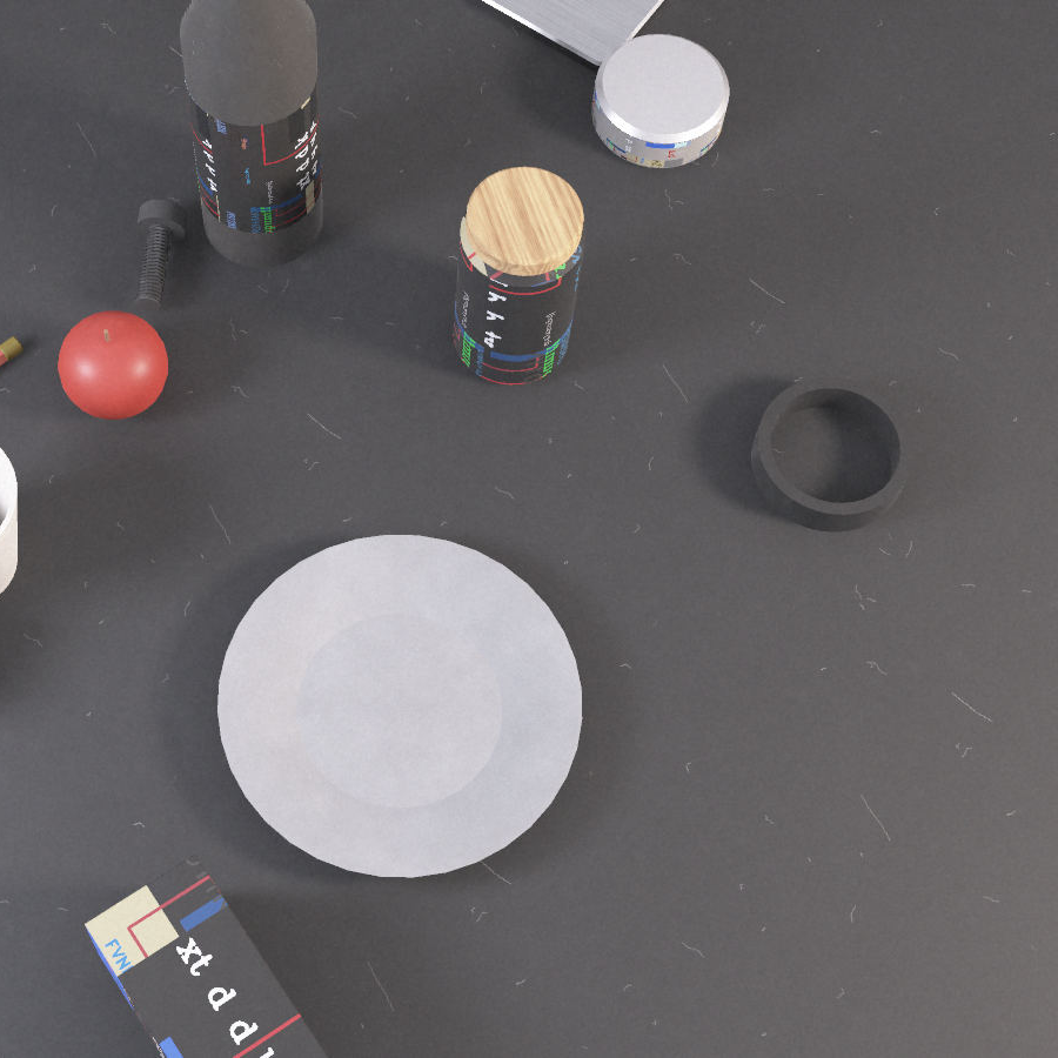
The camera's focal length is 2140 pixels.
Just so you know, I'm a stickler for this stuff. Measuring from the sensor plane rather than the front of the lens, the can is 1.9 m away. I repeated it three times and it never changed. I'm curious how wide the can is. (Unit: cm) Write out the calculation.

Depth ≈ 190.0 cm (from the question)
Opposite edges: (595, 88), (724, 114)
Size in pixels = sqrt((724 - 595)^2 + (114 - 88)^2) = 132 px
True size = depth * size in pixels / focal length = 190.0 * 132 / 2140 = 11.7 cm
